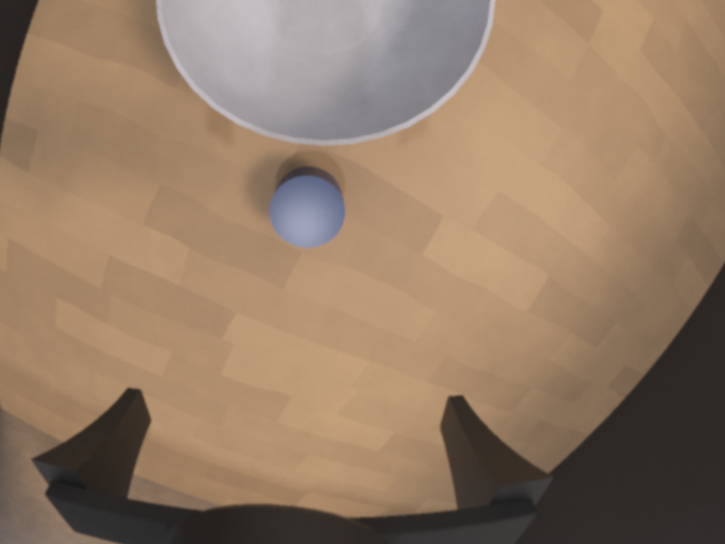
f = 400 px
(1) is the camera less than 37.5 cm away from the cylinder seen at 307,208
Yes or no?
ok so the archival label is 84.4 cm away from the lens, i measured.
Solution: Yes.
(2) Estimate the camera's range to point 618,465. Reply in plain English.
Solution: The camera sees point 618,465 at a depth of 40.2 cm.
